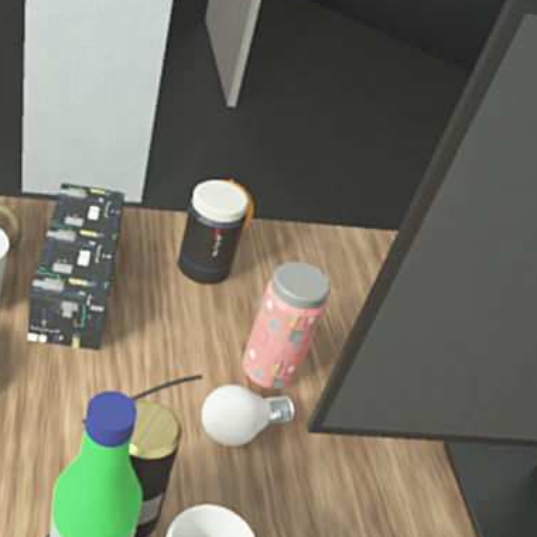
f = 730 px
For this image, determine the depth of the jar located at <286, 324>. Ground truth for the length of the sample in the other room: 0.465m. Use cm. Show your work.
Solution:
Physical size ≈ 13.7 cm
Edges: (260, 383), (309, 265)
Size in pixels = √((309 - 260)² + (383 - 265)²) = 128 px
Depth = focal length · physical size / size in pixels = 730 · 13.7 / 128 = 78.1 cm
